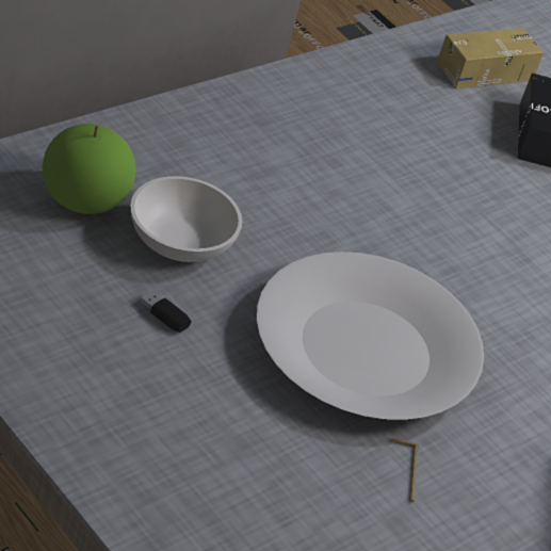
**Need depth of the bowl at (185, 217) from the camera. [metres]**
roughly 1.33 meters

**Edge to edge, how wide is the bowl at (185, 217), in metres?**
roughly 0.09 meters

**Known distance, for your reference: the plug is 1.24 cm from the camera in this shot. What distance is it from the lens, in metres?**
Roughly 1.24 meters. The 1.24 cm figure must have the wrong number or unit.

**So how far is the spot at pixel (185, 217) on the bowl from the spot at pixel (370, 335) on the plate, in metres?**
roughly 0.18 meters

